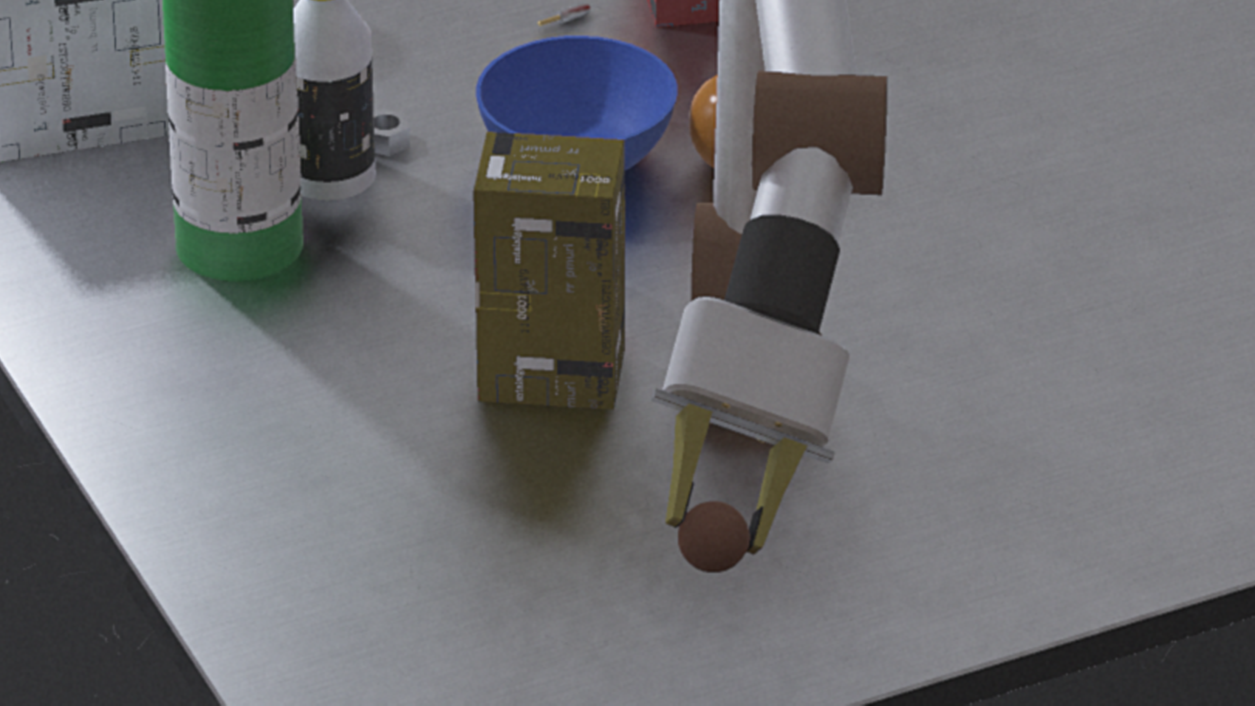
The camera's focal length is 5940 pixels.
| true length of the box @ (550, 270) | 0.6 feet |
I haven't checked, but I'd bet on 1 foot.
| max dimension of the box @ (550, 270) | 0.6 feet |
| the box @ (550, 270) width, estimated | 0.3 feet |
